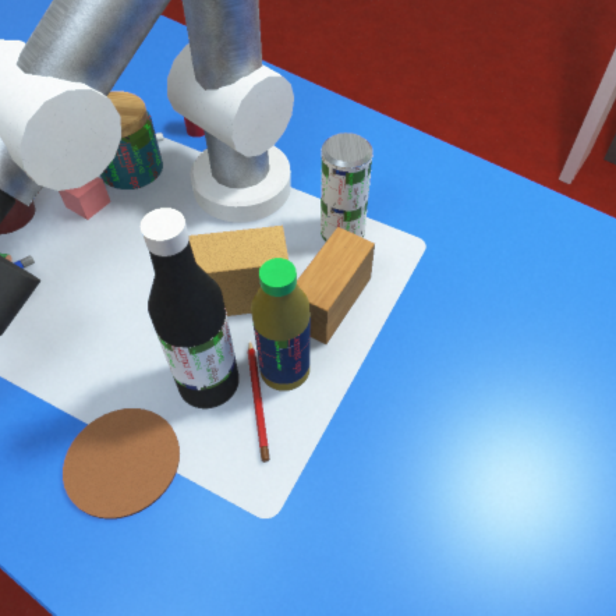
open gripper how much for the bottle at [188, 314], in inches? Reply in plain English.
About 2.3 inches across.

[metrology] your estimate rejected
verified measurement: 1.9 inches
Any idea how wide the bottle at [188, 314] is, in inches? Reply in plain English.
Based on your figure, 1.9 inches.

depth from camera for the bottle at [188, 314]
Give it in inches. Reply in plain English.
The depth is 15.4 inches.

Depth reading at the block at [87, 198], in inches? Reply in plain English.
The depth is 23.2 inches.

